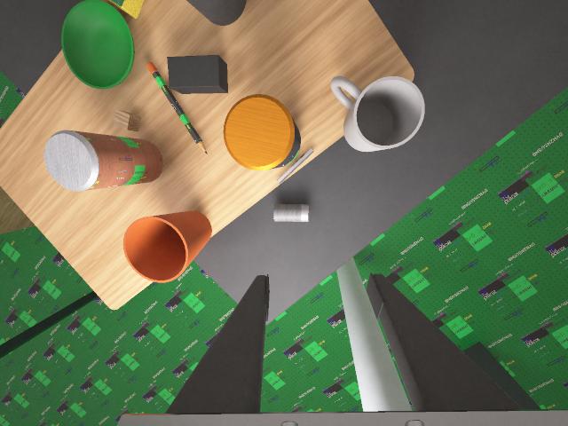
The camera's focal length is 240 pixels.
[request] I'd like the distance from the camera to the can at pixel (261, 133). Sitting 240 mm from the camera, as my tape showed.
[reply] Using the given value, 240 mm.
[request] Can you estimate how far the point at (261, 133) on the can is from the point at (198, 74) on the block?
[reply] It comes to 152 mm.
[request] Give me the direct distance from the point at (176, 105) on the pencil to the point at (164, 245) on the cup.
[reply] Straight line: 209 mm.
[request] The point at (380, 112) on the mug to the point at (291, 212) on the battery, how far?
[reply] It comes to 180 mm.
